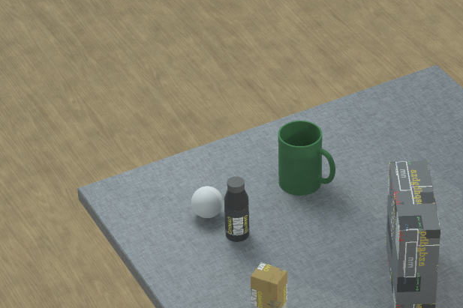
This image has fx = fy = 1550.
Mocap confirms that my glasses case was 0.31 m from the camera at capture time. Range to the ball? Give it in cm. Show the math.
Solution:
True size: about 5.4 cm
Edge pixels: (191, 202), (222, 202)
Size in the image = 222 - 191 = 31 px
Depth = focal length * true size / size in the image = 1550 * 5.4 / 31 = 270.0 cm
